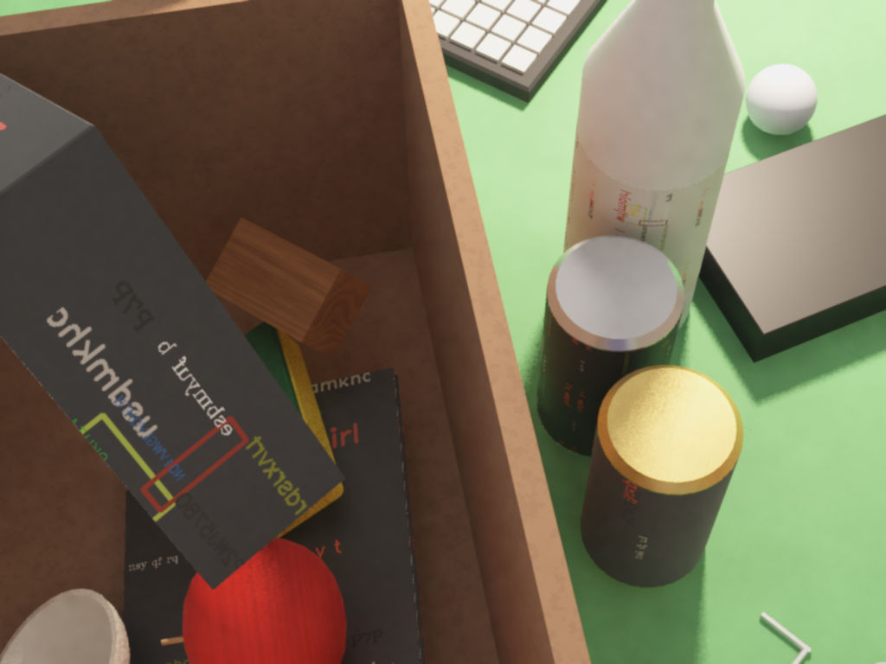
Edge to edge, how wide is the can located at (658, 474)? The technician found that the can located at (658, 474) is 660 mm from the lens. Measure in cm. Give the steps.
Distance from the camera ~ 66.0 cm, as given
Opposite edges: (591, 454), (724, 498)
Apparent size = sqrt((724 - 591)**2 + (498 - 454)**2) = 140 px
Focal length ~ 1430 px
Physical size = distance from the camera * apparent size / focal length = 66.0 * 140 / 1430 = 6.5 cm
